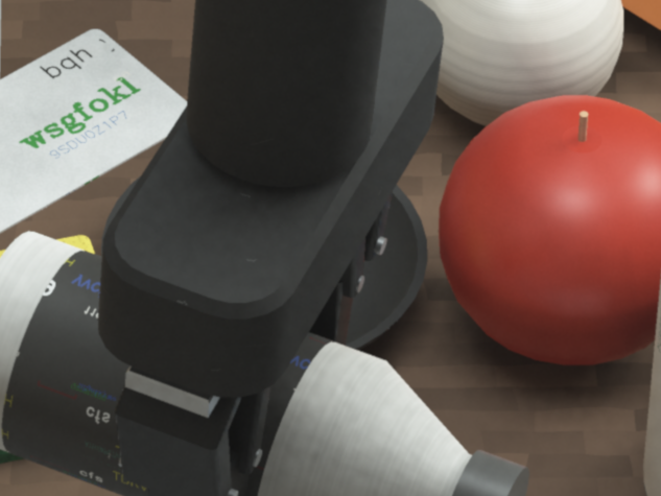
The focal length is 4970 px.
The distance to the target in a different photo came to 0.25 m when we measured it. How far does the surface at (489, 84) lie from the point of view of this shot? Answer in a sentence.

The surface at (489, 84) has a depth from the camera of 1.53 m.

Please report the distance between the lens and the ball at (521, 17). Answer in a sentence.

Along the camera's viewing axis, the ball at (521, 17) is 1.53 m out.

